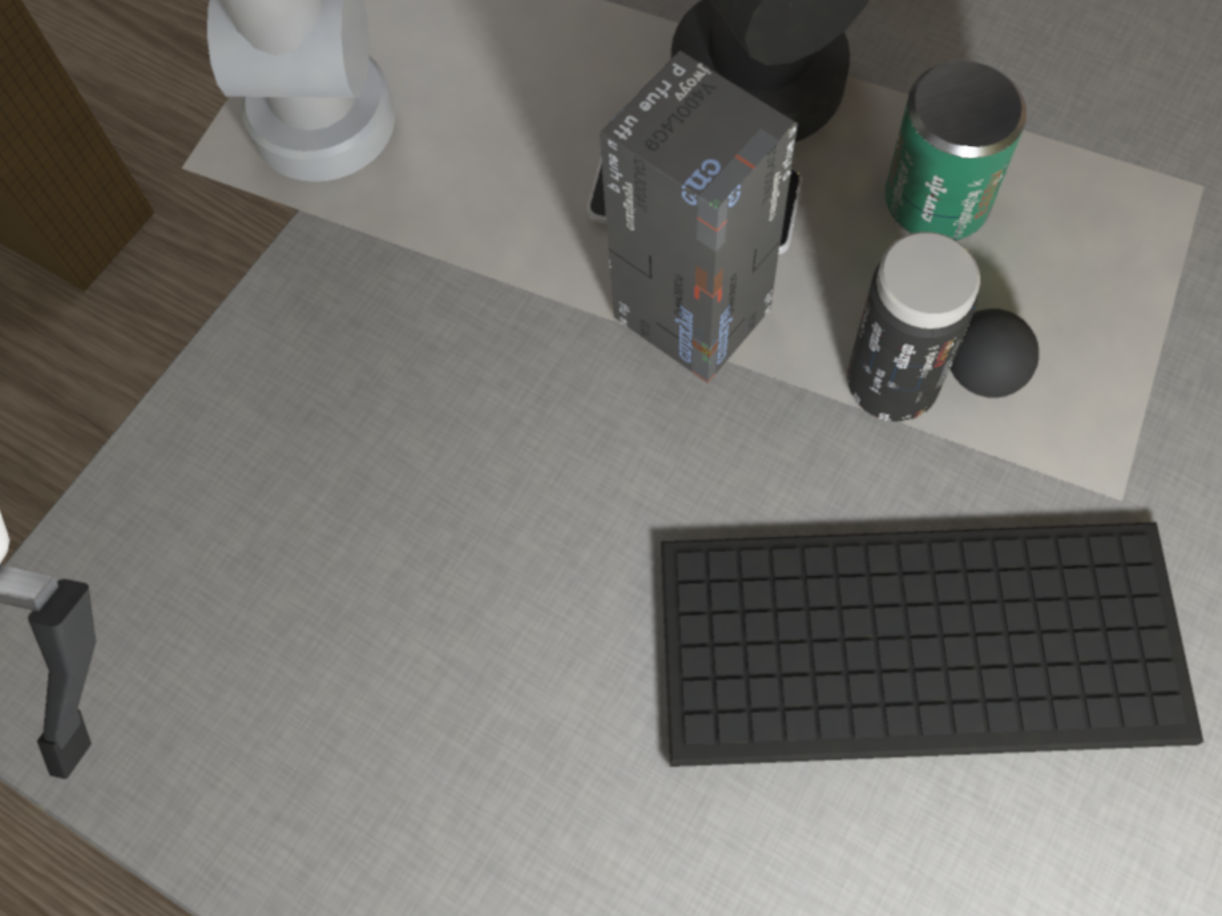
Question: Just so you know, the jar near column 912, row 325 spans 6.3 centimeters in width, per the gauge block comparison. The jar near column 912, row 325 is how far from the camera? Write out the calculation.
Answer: Real size ≈ 6.3 cm (as stated)
Edges: (864, 311), (959, 342)
Apparent size = √((959 - 864)² + (342 - 311)²) = 100 px
Focal length ≈ 1370 px
Distance from the camera = focal length · real size / apparent size = 1370 · 6.3 / 100 = 86.3 cm
